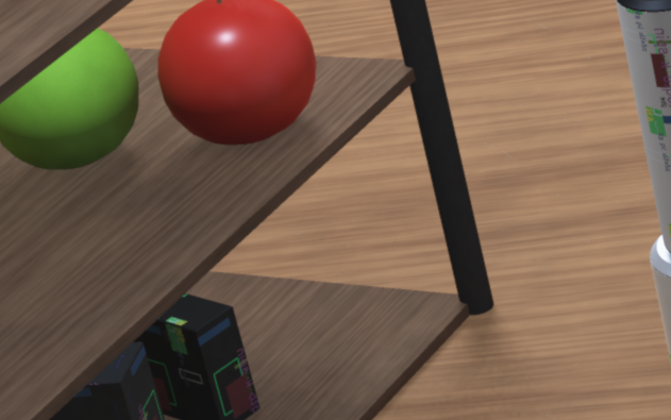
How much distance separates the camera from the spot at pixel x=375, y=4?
~2.14 metres
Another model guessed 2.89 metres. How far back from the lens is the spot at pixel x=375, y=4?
~2.14 metres
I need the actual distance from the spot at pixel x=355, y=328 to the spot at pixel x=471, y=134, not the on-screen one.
~0.25 metres
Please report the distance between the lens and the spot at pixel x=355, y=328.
~1.7 metres
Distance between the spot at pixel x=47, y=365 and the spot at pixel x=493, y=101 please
~0.6 metres
